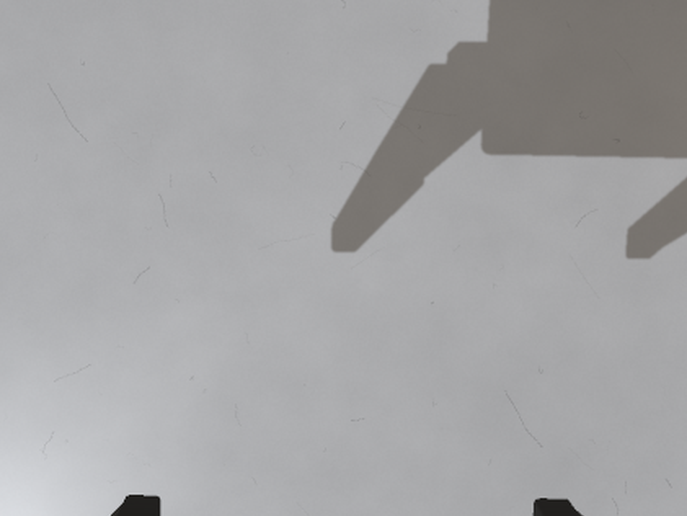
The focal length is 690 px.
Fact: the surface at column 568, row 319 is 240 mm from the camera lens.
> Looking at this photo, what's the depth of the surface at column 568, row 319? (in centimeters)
24 centimetres
